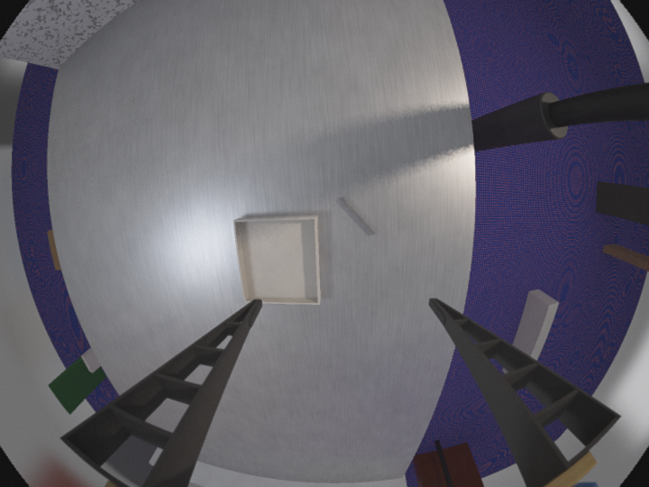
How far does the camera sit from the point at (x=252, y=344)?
38.2 centimeters
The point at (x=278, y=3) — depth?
23.7 centimeters
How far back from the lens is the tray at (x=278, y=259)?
33.7 centimeters
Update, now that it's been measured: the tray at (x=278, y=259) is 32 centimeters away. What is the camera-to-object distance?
32 centimeters
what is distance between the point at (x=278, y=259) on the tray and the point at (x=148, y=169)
26.6 centimeters
